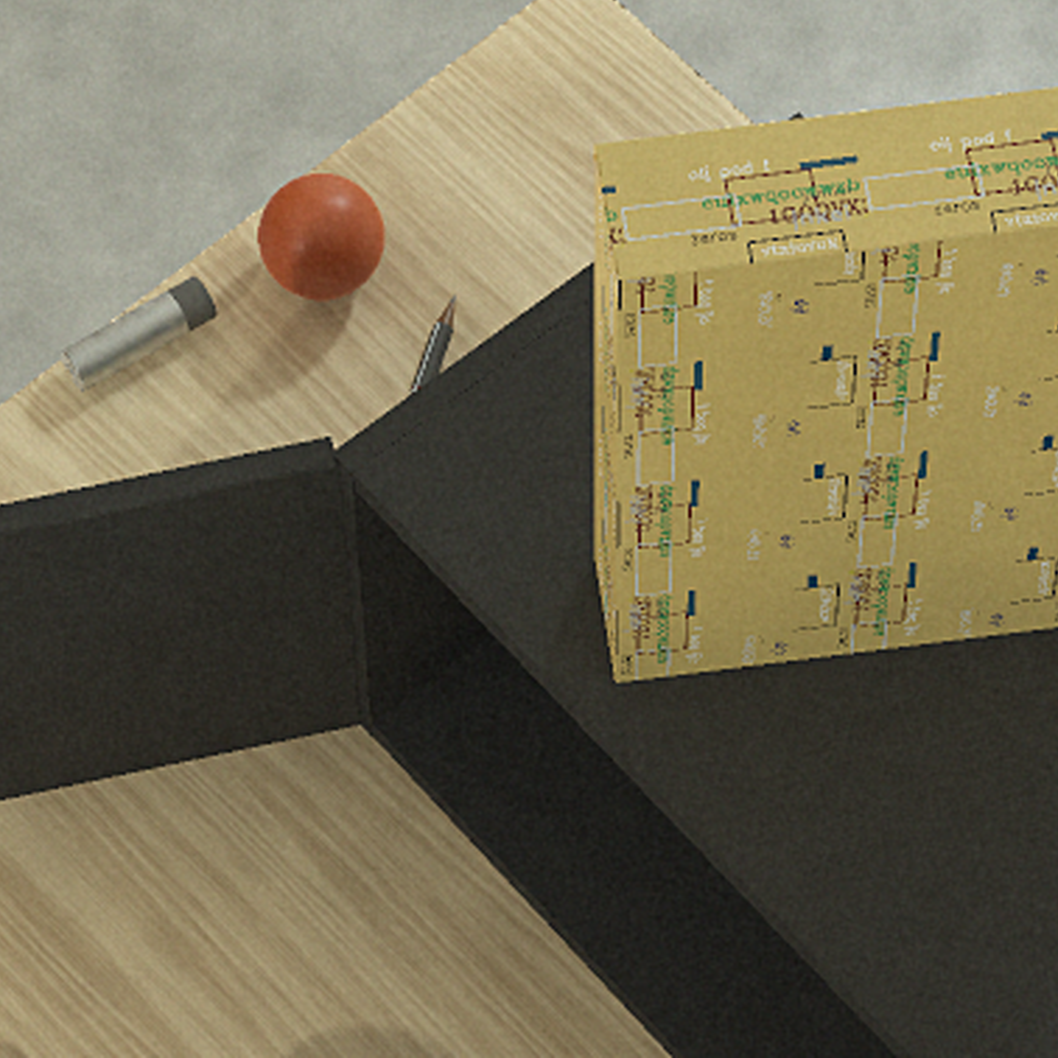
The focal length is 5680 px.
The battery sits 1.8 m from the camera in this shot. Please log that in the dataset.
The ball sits 1.8 m from the camera.
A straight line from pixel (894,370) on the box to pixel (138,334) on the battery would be 0.4 m long.
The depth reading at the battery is 1.8 m.
